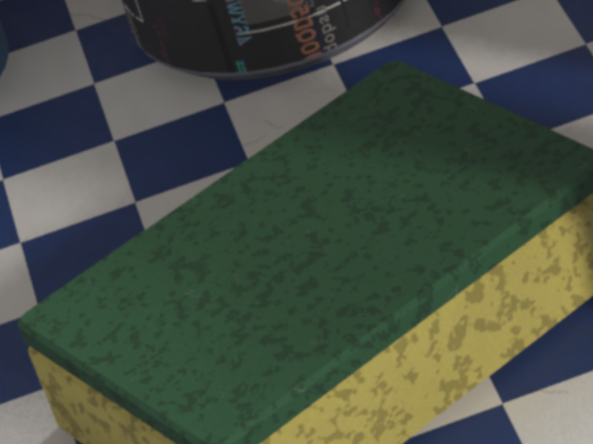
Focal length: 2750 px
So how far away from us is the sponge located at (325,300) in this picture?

Measured from the camera, the sponge located at (325,300) is 531 millimeters away.

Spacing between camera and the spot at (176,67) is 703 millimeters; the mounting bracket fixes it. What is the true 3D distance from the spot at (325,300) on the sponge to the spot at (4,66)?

Straight-line distance, the spot at (325,300) on the sponge to the spot at (4,66): 195 millimeters.

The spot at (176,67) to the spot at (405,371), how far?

Measured in 3D, the distance from the spot at (176,67) to the spot at (405,371) is 164 millimeters.

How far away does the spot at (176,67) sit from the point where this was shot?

Measured from the camera, the spot at (176,67) is 703 millimeters away.

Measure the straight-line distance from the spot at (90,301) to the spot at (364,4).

The vector from the spot at (90,301) to the spot at (364,4) has a length of 140 millimeters.

